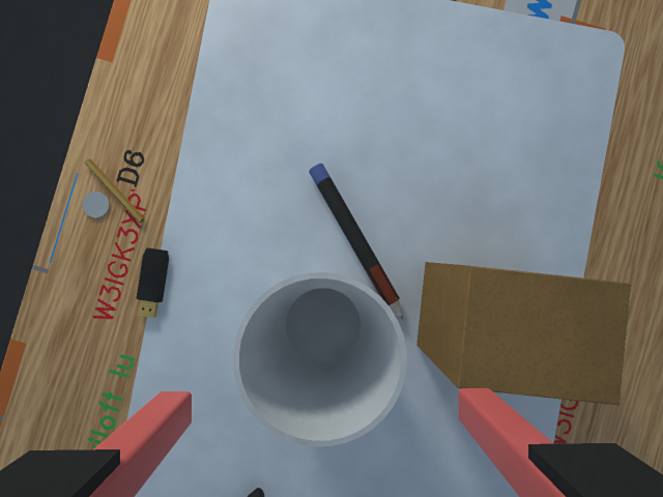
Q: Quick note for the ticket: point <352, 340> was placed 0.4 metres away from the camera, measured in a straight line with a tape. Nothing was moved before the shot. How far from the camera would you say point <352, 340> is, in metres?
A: 0.4
